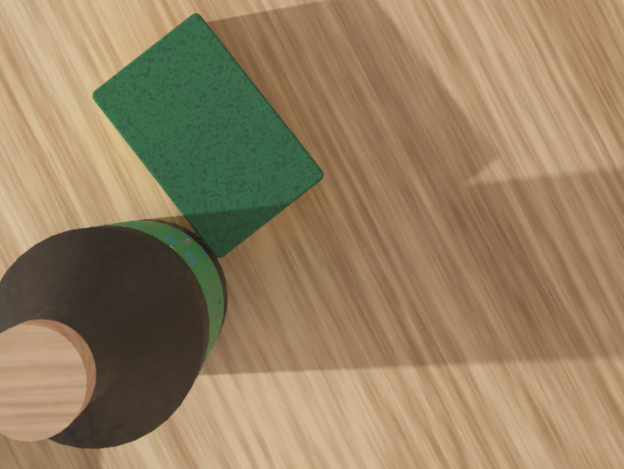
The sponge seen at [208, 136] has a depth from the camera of 620 millimeters.
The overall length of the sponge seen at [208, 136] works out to 96 millimeters.
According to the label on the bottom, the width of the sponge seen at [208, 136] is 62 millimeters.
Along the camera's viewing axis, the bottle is 392 millimeters out.
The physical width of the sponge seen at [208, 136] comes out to 62 millimeters.
